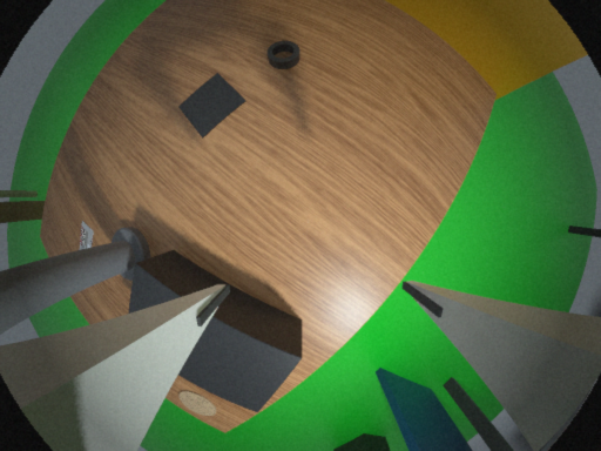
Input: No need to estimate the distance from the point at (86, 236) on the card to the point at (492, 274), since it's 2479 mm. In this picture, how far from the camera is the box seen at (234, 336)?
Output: 249 mm
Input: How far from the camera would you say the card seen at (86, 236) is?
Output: 354 mm
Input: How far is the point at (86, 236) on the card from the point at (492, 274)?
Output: 2479 mm
